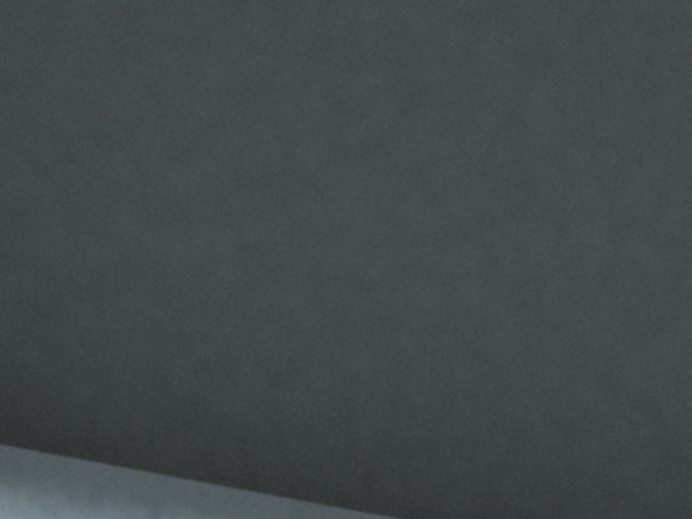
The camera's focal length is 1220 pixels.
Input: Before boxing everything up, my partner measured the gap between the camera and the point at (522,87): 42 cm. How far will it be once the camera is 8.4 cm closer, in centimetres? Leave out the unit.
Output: 33.6
